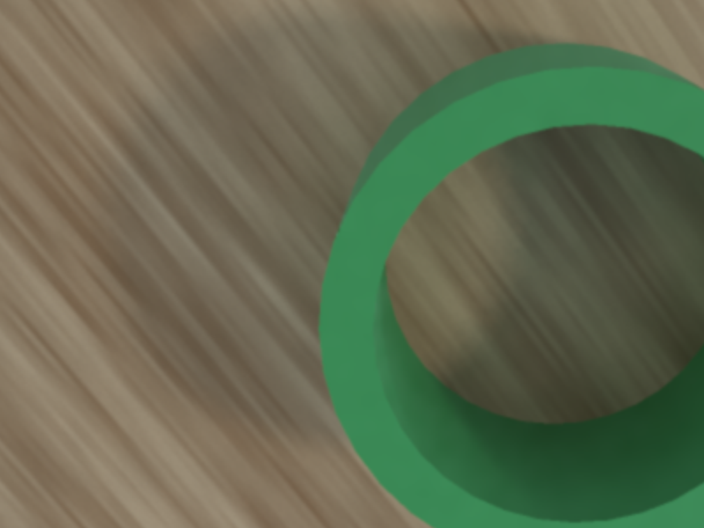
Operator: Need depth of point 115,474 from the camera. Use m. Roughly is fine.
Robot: 0.28m
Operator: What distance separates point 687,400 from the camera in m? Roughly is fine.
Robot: 0.25m
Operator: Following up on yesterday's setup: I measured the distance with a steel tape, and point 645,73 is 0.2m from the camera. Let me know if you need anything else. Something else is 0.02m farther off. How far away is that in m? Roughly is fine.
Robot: 0.22m
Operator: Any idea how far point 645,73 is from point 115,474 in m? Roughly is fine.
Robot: 0.15m
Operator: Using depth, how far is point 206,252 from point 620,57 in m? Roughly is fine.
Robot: 0.1m
